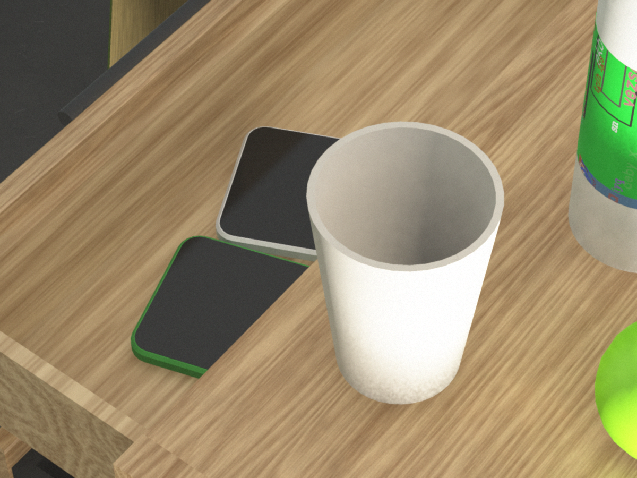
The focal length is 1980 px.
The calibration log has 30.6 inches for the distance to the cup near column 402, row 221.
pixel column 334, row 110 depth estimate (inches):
40.1
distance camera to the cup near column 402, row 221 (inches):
30.6
